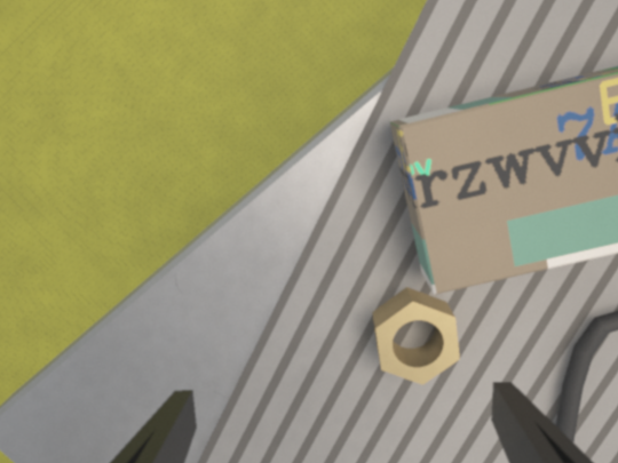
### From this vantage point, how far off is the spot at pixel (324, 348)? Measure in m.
about 0.189 m

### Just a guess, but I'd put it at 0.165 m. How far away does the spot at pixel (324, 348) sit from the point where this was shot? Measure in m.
about 0.189 m

